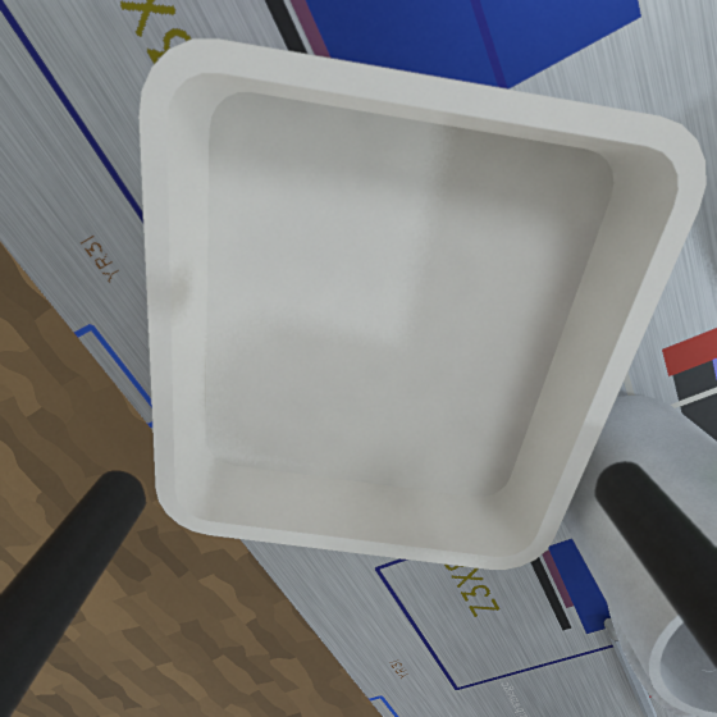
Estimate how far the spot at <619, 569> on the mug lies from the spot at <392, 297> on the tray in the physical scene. About 11.6 centimeters, straight-line.
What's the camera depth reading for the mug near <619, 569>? Looks like 13.9 centimeters.
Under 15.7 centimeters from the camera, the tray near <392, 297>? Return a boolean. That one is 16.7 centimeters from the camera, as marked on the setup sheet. false
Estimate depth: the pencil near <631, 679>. The camera is 25.1 centimeters from the pencil near <631, 679>.
